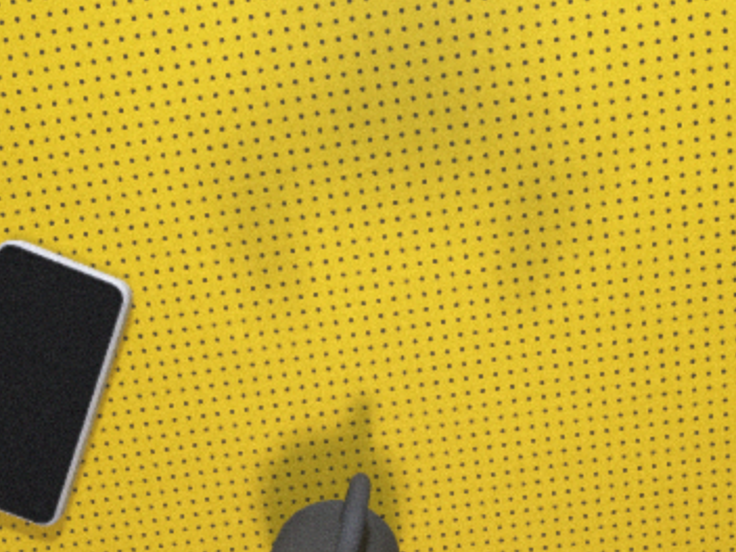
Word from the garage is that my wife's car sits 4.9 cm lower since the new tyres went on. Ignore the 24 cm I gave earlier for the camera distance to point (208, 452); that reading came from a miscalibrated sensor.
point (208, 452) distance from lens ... 31.1 cm
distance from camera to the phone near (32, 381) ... 30.6 cm
